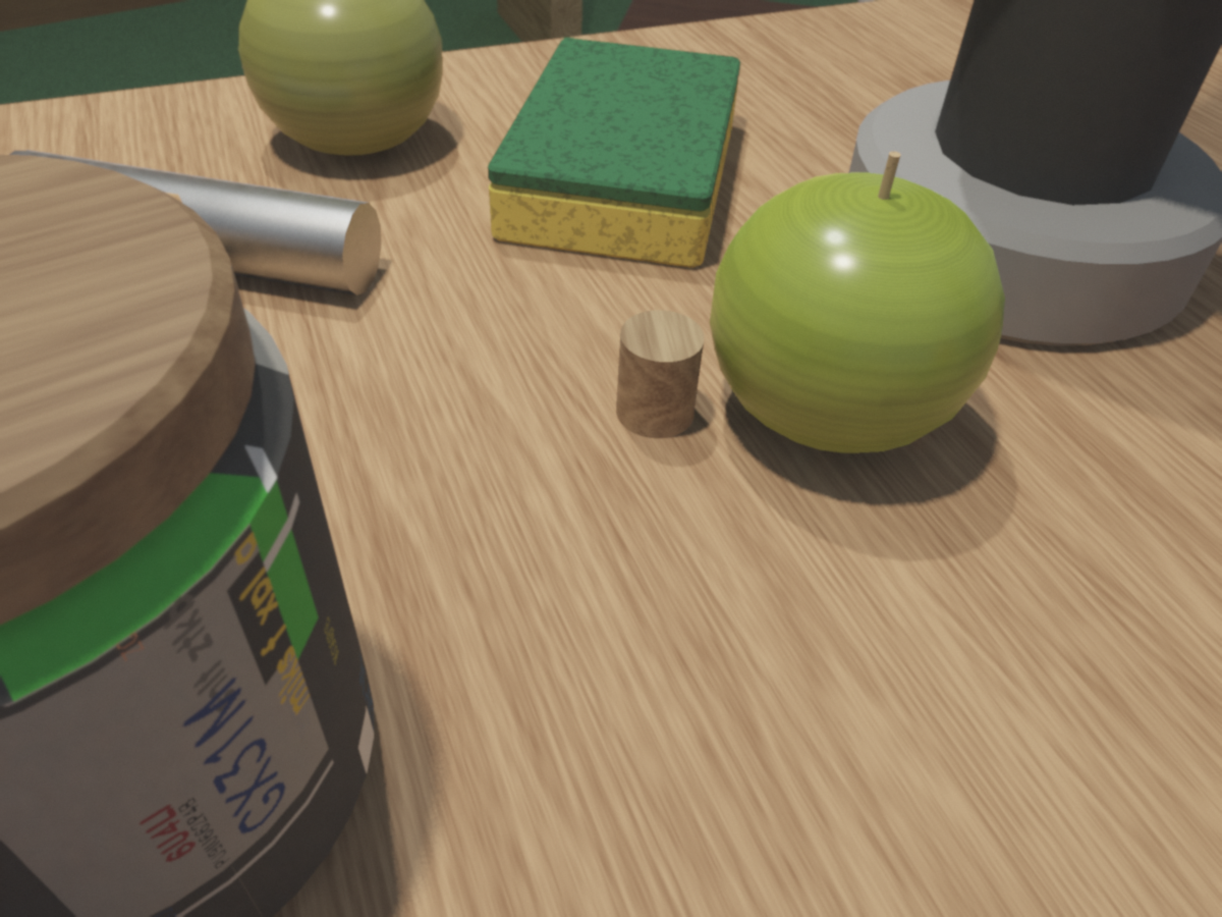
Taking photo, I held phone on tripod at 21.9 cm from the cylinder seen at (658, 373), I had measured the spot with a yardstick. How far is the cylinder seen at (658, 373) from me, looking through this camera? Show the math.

Distance from the camera = 21.9 cm (from the question)
Answer: 21.9 cm
